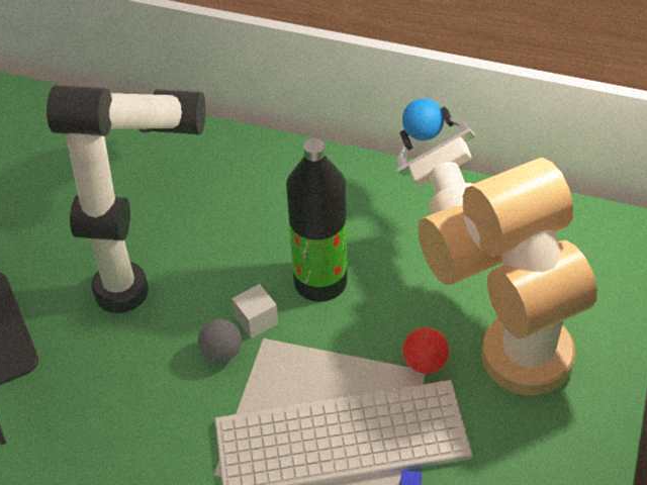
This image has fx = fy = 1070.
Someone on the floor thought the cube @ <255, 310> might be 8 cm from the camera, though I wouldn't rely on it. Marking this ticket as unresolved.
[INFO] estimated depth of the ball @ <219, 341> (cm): 161
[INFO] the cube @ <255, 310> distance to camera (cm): 165
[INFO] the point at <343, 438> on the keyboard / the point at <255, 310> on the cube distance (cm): 25
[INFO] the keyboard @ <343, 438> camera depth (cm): 155
